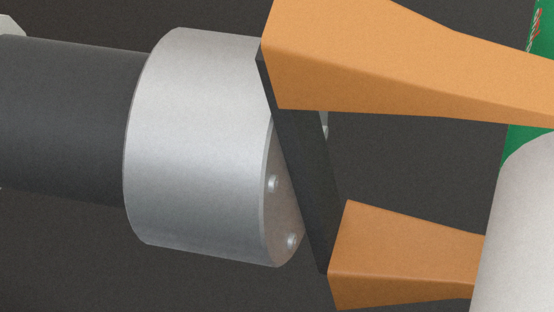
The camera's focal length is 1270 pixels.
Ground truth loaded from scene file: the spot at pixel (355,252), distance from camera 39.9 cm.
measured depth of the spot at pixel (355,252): 39.9 cm
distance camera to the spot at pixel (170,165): 34.3 cm
